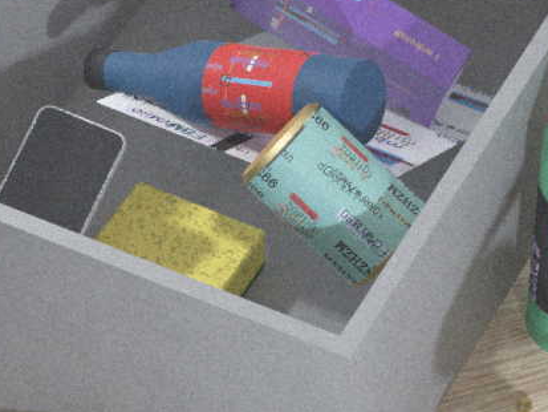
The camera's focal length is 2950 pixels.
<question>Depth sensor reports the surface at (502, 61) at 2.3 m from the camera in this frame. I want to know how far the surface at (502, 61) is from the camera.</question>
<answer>It's 2.3 m, as stated.</answer>
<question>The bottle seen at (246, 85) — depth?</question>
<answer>Depth: 2.02 m.</answer>
